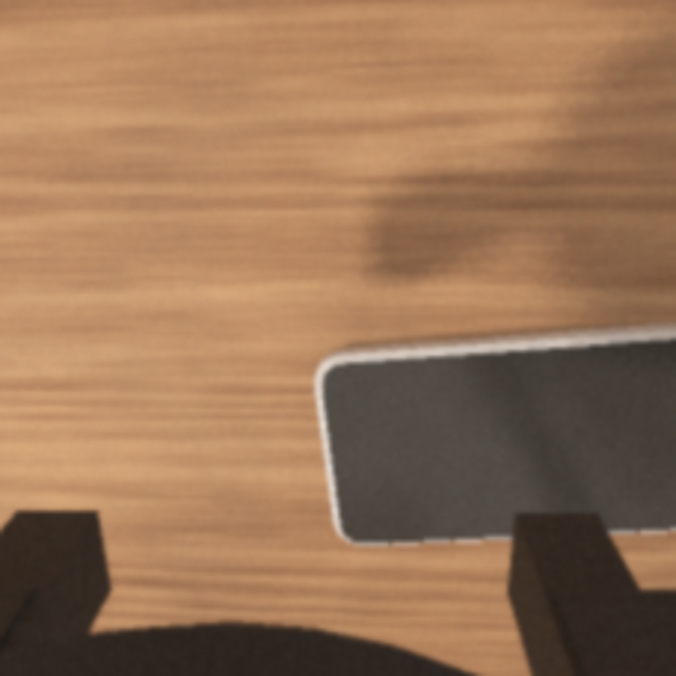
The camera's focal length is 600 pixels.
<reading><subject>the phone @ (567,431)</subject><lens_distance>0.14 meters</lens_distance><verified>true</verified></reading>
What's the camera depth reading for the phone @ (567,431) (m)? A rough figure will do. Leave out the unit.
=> 0.14
